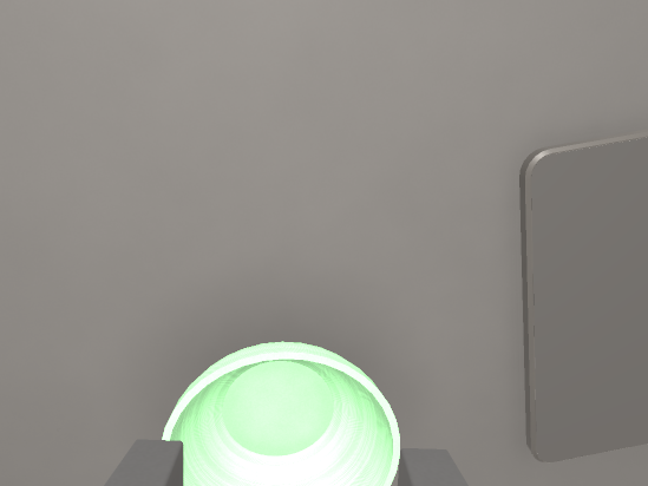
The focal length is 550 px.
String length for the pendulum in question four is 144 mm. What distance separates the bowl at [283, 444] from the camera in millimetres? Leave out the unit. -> 257
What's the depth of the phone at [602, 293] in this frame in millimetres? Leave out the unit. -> 248
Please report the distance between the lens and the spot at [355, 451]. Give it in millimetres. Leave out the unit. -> 248
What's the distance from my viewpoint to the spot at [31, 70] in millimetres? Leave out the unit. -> 199
